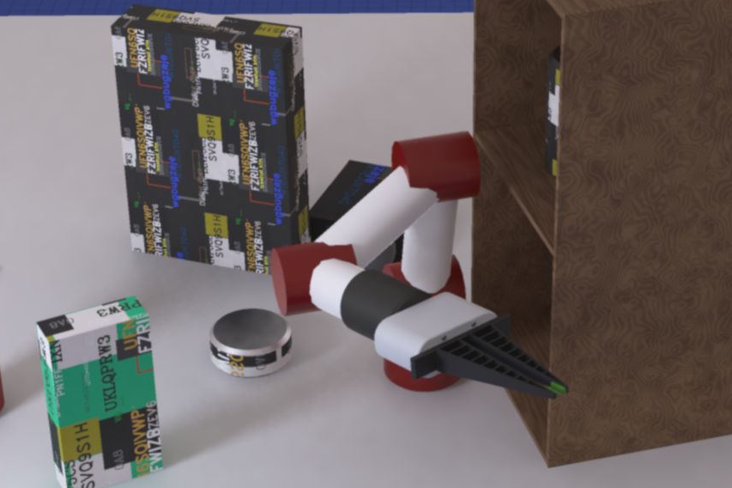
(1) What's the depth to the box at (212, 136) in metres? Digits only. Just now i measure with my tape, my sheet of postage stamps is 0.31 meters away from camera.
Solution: 2.14
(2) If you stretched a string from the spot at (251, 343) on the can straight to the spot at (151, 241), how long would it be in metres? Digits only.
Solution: 0.26
